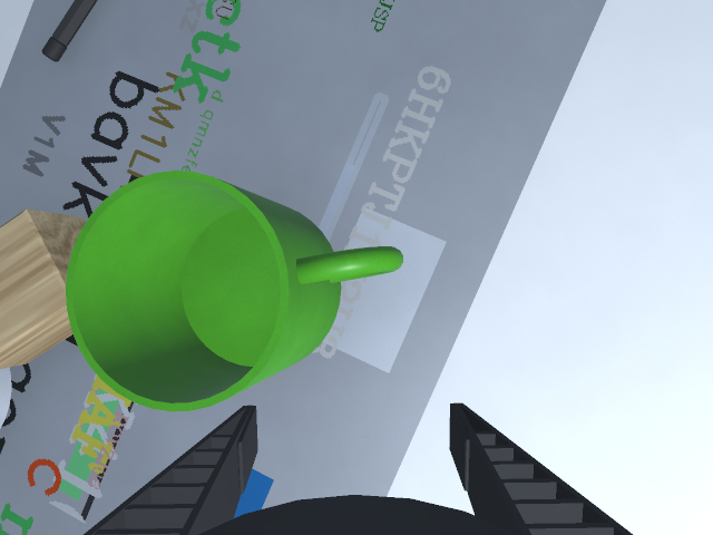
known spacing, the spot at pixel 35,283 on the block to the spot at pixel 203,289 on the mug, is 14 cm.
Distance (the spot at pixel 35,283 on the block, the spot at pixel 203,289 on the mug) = 14 cm
